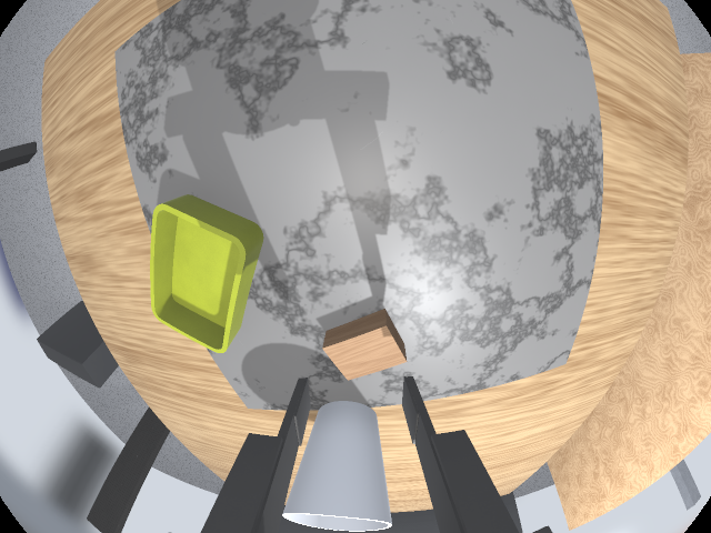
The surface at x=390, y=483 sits 33 centimetres from the camera.
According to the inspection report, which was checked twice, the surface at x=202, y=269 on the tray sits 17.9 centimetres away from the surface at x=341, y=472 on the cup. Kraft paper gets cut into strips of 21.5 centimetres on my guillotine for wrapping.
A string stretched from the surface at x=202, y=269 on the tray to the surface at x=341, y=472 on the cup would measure 17.9 centimetres.
